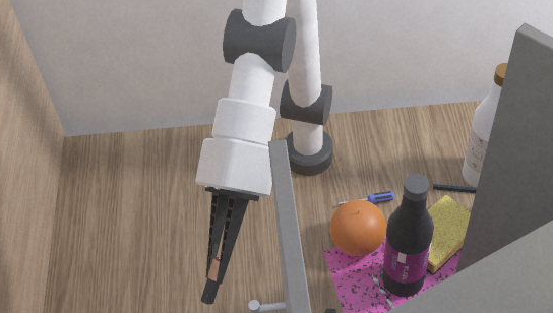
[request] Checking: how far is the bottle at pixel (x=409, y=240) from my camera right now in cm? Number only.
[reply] 99.1
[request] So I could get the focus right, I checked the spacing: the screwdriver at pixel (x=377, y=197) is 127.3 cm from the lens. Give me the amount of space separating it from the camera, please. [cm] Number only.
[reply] 127.3
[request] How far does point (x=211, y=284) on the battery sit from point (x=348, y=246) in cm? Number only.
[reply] 33.5
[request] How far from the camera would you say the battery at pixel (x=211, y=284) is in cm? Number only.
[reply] 89.7
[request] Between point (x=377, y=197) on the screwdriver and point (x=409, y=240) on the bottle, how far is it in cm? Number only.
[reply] 22.2
